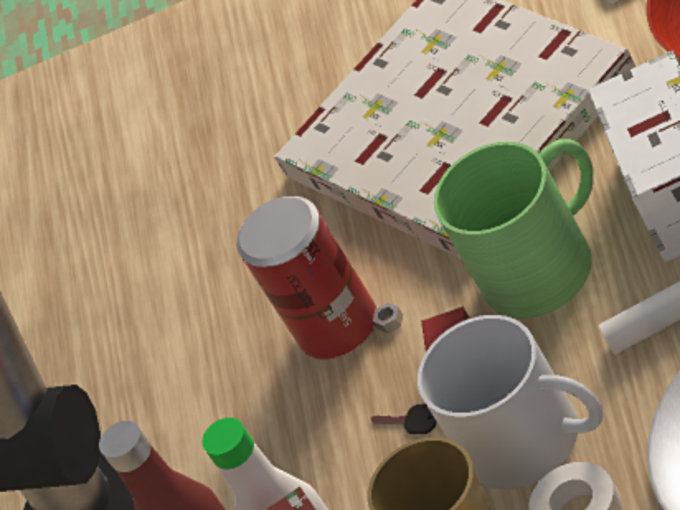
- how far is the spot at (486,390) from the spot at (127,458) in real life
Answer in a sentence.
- In the real scene, the spot at (127,458) and the spot at (486,390) are separated by 0.32m, point to point.
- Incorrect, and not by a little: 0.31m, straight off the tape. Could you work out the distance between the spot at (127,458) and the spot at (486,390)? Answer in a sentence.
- The vector from the spot at (127,458) to the spot at (486,390) has a length of 0.31m.
